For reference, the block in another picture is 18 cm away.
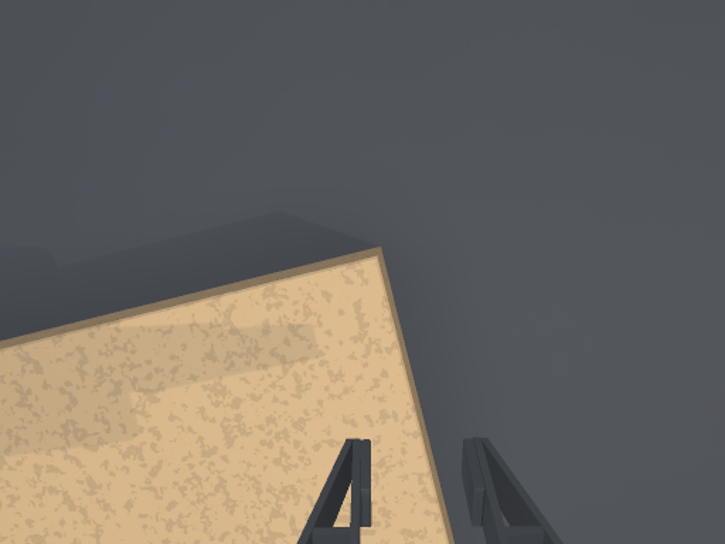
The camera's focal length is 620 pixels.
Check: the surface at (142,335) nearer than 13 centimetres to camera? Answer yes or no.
No
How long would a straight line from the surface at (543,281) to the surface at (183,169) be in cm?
15.5 centimetres
